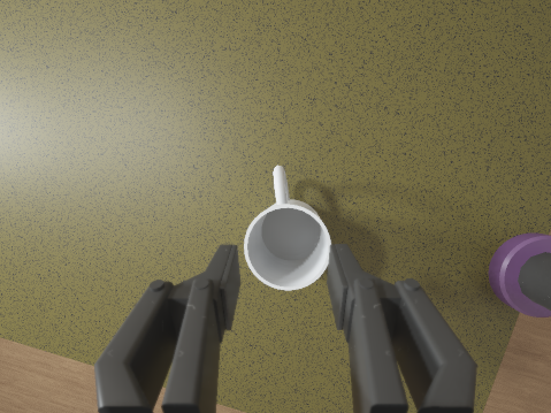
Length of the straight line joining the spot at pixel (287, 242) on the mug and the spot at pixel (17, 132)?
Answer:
36.2 centimeters.
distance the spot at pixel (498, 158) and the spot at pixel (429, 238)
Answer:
11.4 centimeters.
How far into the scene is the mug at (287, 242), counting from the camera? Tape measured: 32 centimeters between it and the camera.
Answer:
32 centimeters.
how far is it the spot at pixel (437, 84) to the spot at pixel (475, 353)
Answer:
31.7 centimeters.
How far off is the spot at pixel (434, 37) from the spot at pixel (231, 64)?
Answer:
22.7 centimeters.
